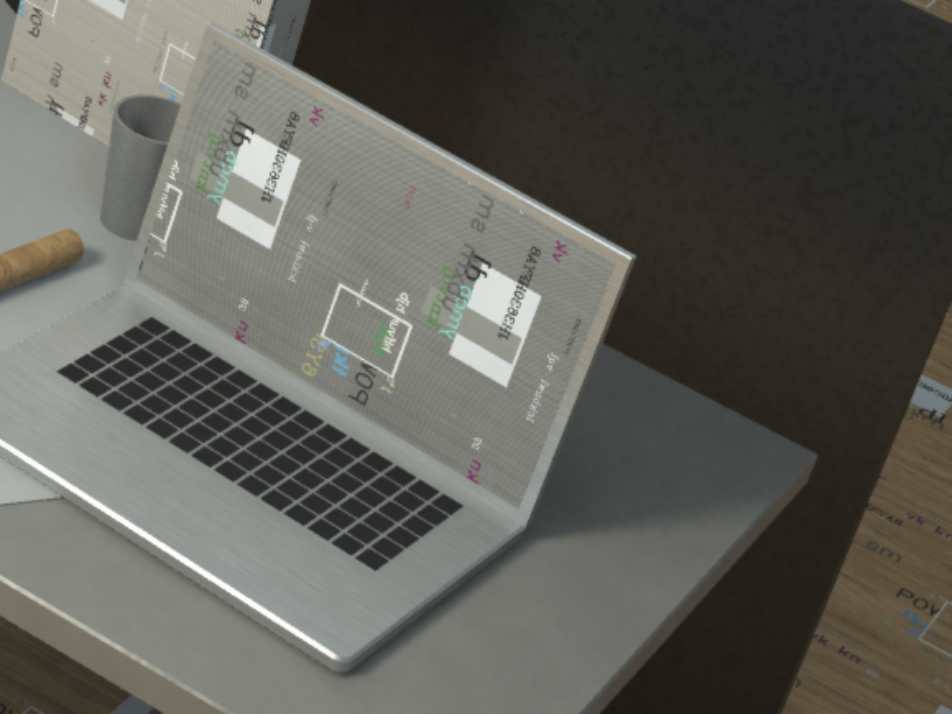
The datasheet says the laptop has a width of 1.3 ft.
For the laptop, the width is 1.3 ft.
